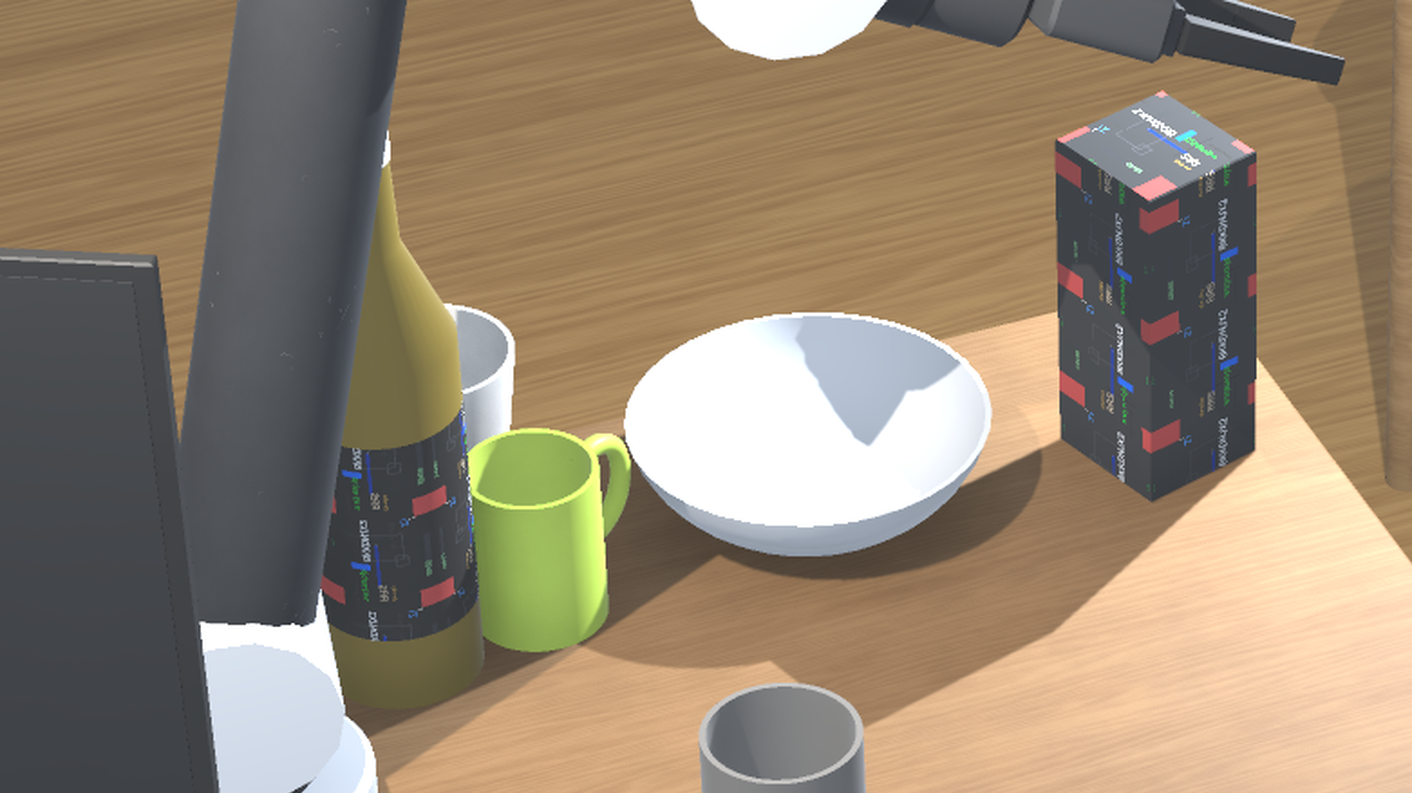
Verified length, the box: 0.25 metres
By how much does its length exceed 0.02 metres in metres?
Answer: 0.23 metres.
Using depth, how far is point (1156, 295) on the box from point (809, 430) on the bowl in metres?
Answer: 0.27 metres.
